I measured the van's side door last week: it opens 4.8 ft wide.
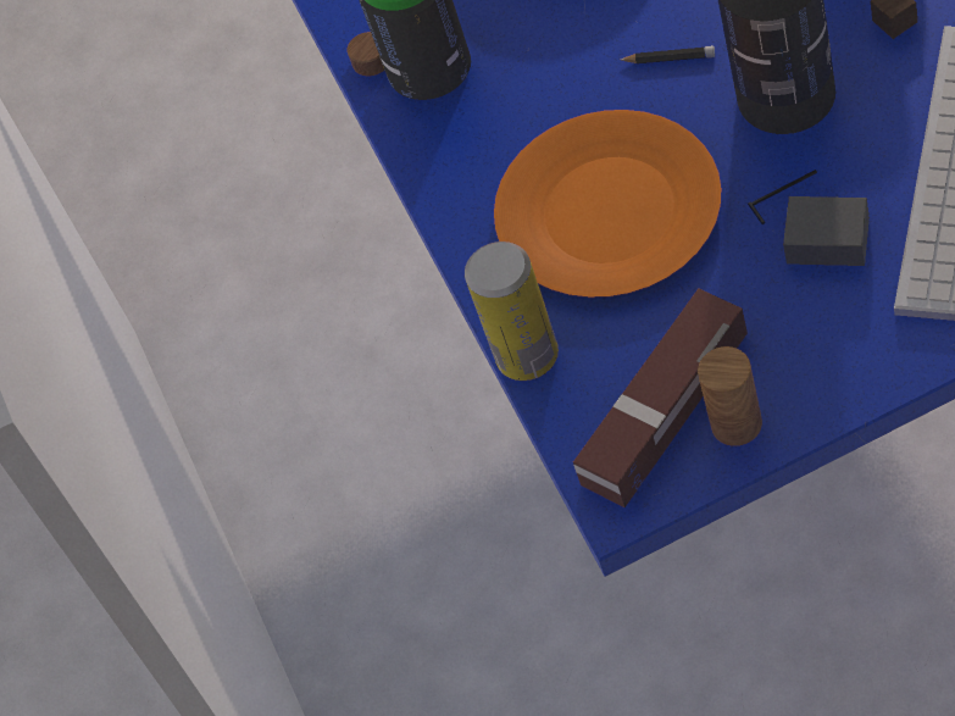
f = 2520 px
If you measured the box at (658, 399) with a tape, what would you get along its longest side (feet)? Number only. 0.6
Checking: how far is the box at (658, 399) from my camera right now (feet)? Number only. 6.6
